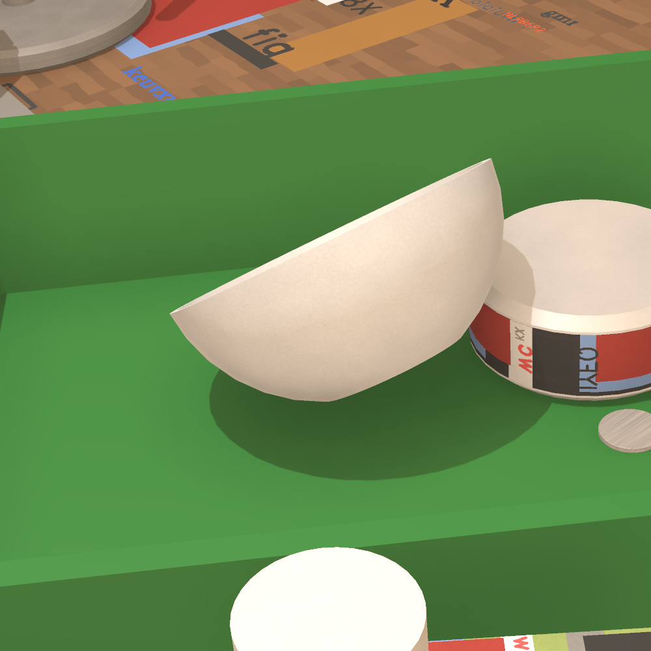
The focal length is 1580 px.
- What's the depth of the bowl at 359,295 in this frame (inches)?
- 18.6 inches
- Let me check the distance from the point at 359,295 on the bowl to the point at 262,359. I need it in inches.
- 1.6 inches
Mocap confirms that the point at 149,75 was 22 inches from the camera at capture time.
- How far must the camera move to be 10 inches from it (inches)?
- 12 inches
